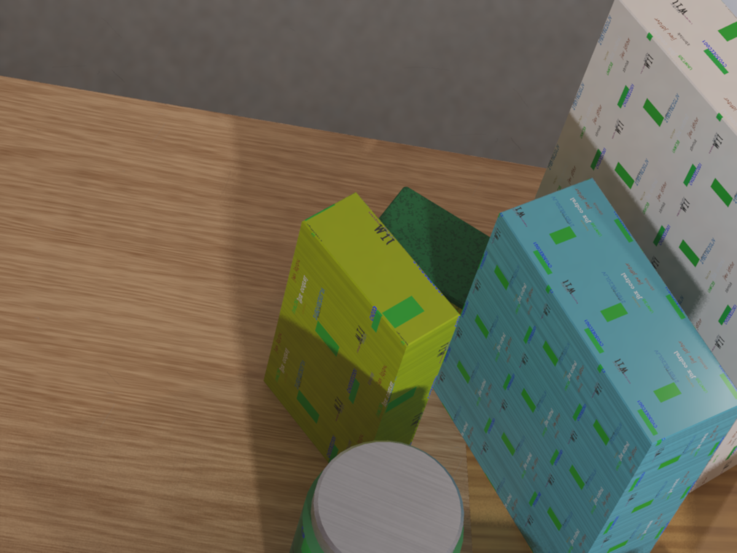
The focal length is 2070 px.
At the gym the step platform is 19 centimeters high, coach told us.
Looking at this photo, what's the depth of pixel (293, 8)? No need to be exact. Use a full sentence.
The camera depth at pixel (293, 8) is 169 centimeters.
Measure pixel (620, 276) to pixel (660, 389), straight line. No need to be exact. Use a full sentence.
Between pixel (620, 276) and pixel (660, 389), the distance is 7 centimeters.
